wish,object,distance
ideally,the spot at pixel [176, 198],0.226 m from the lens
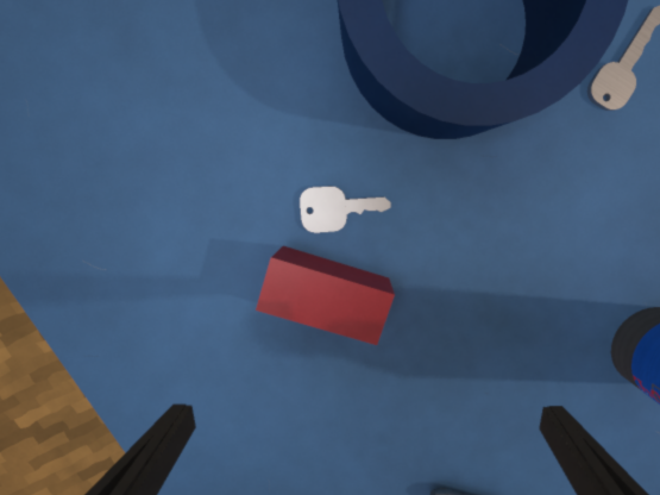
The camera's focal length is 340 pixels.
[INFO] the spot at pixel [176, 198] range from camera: 0.184 m.
